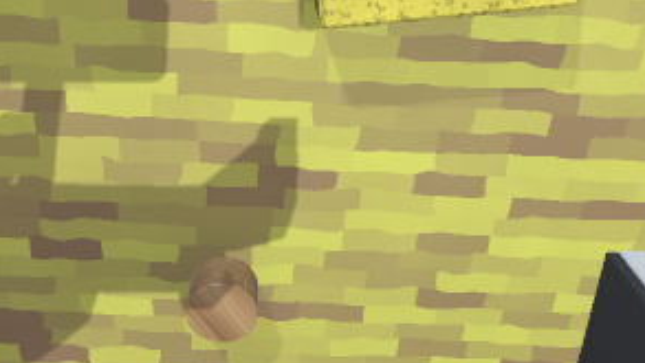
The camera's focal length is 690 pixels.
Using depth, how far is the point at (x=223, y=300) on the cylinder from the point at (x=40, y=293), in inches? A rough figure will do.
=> 4
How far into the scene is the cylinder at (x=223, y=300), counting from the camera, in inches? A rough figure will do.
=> 13
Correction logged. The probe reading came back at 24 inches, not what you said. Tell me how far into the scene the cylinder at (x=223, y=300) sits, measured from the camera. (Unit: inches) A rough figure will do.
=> 24
